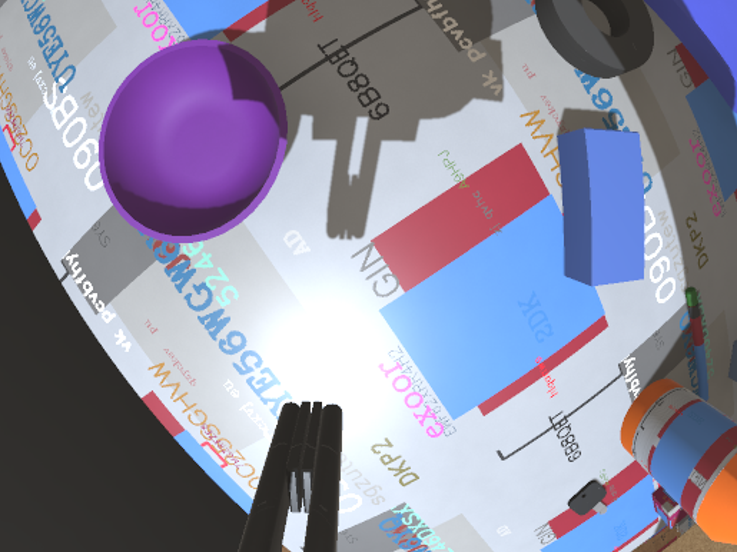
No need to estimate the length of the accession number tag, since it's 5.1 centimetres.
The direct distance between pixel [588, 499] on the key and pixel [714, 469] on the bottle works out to 11.2 centimetres.
